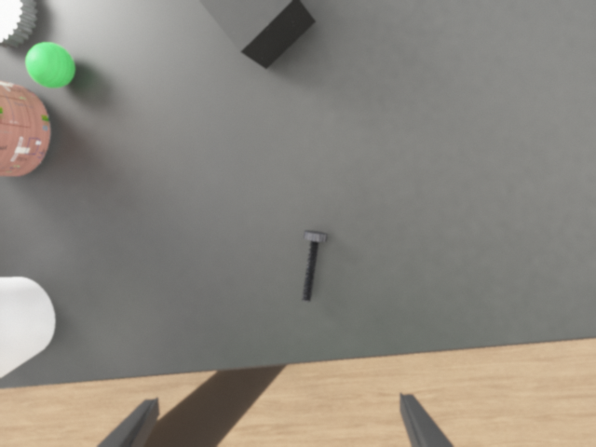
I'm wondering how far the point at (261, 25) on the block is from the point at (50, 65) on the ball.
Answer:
It comes to 15.4 centimetres.
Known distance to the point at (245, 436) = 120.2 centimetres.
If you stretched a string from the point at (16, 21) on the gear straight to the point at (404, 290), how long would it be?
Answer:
33.8 centimetres
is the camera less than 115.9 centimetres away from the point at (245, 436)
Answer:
no
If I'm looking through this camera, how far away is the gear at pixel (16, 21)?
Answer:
The camera is 36 centimetres from the gear at pixel (16, 21).
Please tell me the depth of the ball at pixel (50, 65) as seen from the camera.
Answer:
The depth is 34 centimetres.
